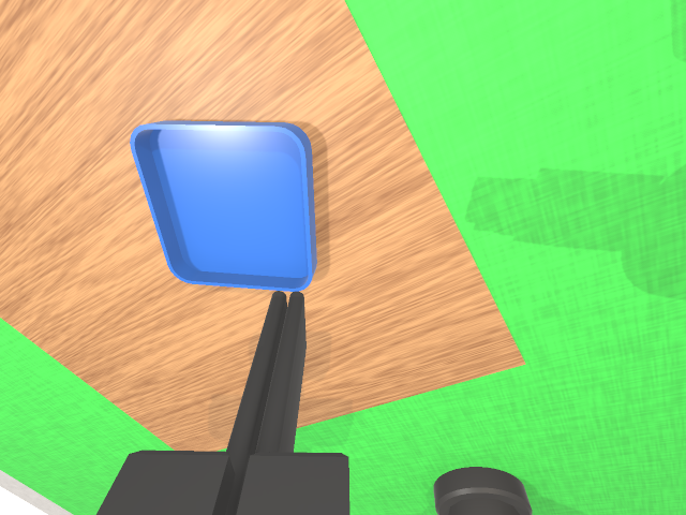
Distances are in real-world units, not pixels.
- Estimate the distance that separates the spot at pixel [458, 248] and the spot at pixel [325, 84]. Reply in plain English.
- Close to 0.121 m.
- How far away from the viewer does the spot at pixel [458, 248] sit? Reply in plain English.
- Roughly 0.197 m.
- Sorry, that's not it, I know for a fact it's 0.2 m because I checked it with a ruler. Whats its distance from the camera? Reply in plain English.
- From what you told me, 0.2 m.
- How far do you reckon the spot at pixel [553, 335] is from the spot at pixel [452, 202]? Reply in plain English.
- Straight line: 0.128 m.
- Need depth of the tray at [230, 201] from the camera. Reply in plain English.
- The depth is 0.2 m.
